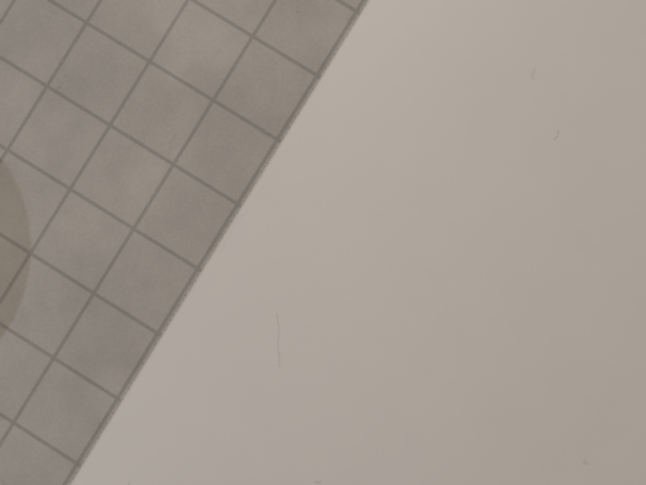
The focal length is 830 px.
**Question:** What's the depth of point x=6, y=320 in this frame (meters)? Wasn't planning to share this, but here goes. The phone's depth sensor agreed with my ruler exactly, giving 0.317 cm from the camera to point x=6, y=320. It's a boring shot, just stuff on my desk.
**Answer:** That 0.317 cm doesn't fit this picture. I'd estimate 0.317 metres.

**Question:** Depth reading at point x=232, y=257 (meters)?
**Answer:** 0.318 metres

